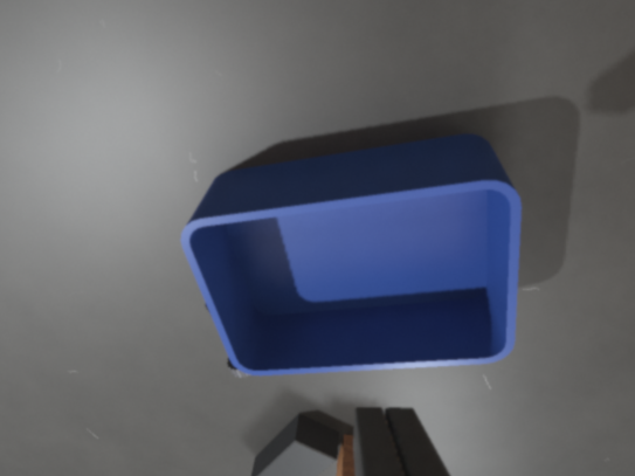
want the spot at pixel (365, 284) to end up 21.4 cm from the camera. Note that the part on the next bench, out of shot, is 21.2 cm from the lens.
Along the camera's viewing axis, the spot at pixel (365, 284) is 23.9 cm out.
